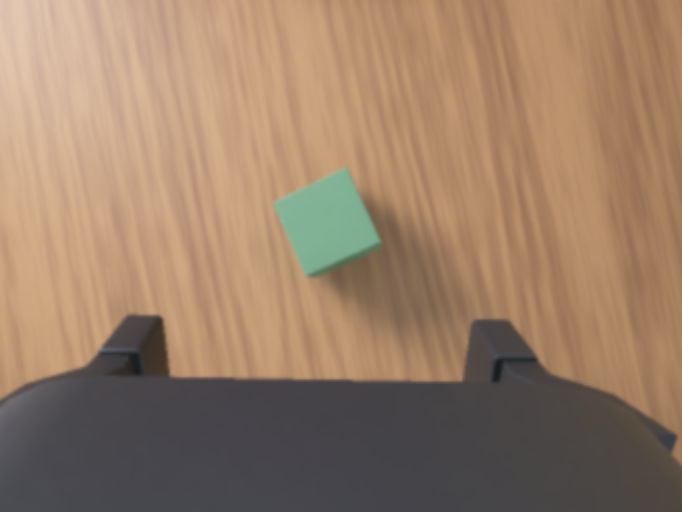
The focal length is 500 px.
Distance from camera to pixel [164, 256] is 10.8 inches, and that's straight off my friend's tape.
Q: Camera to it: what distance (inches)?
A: 10.8 inches, as you mentioned.
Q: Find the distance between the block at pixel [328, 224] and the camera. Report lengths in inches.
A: It's 9.1 inches away.
